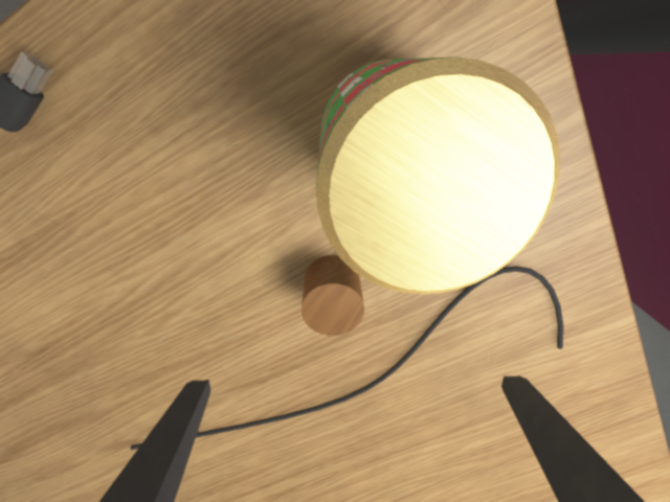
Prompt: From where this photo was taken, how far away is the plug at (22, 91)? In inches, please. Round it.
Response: 7 in

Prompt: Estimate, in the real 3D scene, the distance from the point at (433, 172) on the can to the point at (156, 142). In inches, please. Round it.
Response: 7 in

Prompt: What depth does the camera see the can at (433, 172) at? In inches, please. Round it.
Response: 4 in

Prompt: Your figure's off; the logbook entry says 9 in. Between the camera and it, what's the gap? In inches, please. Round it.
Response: 9 in

